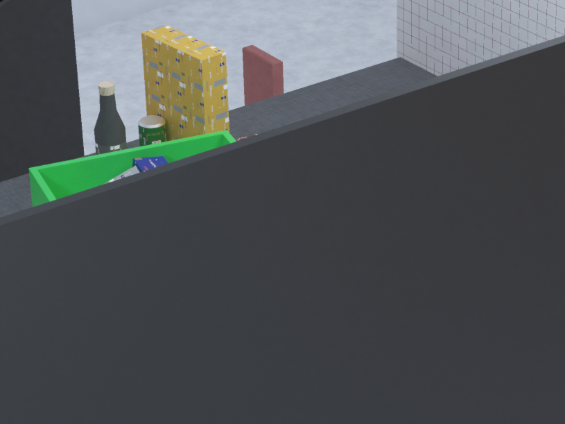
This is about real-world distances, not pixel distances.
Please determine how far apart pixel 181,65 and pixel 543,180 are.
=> My estimate is 2.7 feet.
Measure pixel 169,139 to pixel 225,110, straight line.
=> roughly 0.5 feet
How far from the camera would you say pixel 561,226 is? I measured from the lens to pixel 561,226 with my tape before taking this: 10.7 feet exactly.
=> The camera is 10.7 feet from pixel 561,226.
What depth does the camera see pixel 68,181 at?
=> 11.7 feet from the camera.
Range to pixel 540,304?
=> Depth: 10.8 feet.
